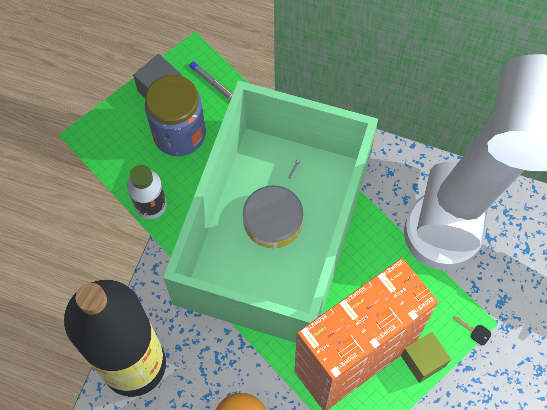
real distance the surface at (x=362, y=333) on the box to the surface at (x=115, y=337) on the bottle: 27.6 cm
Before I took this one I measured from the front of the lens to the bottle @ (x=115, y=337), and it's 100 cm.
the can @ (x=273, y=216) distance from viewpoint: 127.9 cm
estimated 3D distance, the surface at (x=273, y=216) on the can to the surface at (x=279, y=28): 55.6 cm
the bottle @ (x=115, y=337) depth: 100 cm
